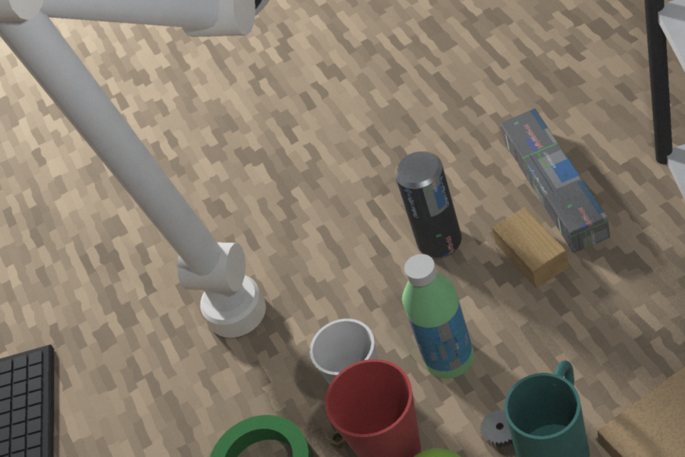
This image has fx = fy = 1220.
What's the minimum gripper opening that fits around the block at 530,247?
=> 0.05 m
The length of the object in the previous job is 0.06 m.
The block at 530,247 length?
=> 0.09 m
